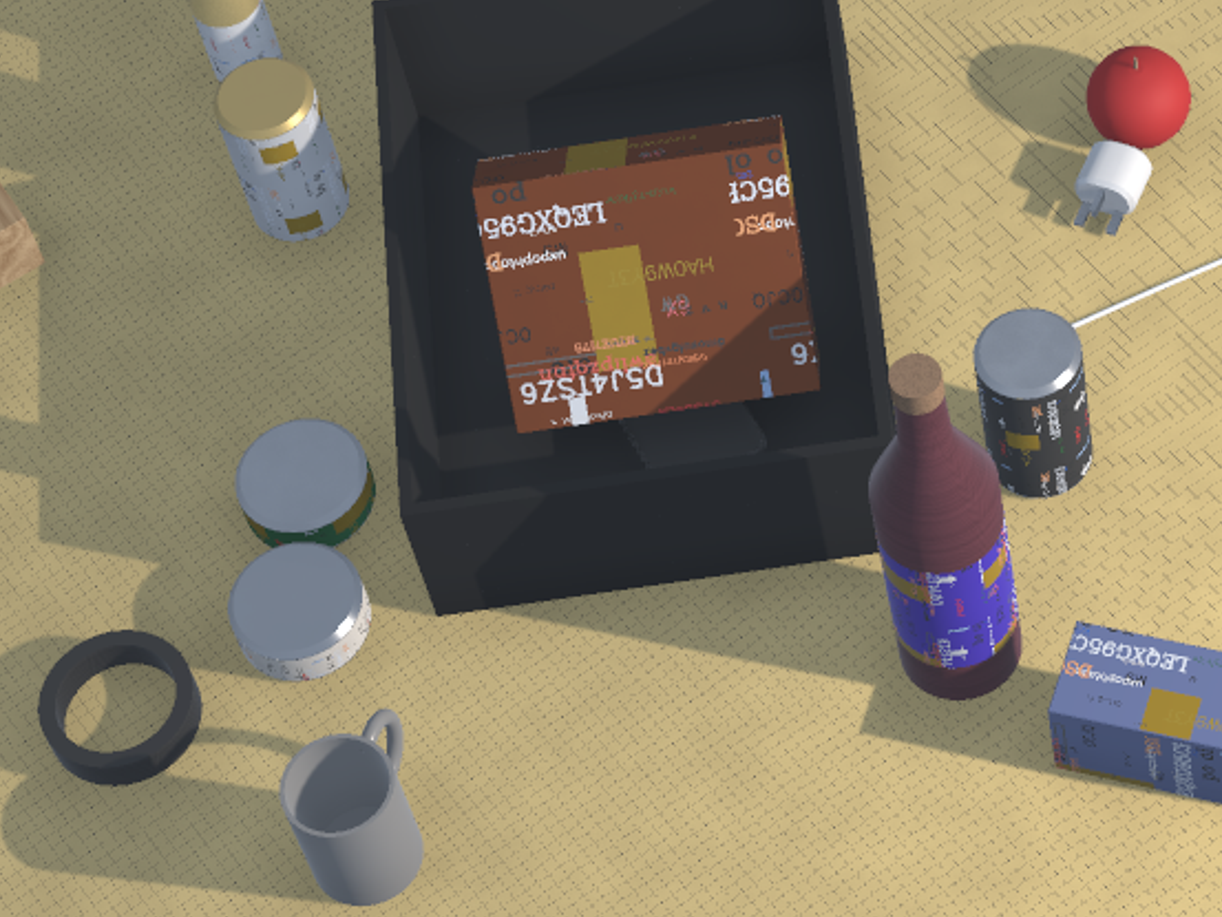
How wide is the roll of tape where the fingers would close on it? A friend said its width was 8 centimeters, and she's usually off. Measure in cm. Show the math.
Distance from the camera: about 266.0 cm
Edges: (48, 743), (191, 672)
Size in the image = sqrt((191 - 48)^2 + (743 - 672)^2) = 160 px
Focal length: about 4320 px
Actual size = distance from the camera * size in the image / focal length = 266.0 * 160 / 4320 = 9.9 cm
